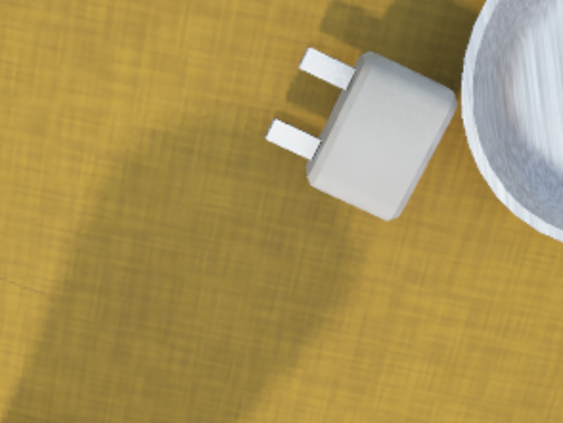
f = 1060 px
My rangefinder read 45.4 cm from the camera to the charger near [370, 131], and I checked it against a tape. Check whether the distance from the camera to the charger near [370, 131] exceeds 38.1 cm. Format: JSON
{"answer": true}

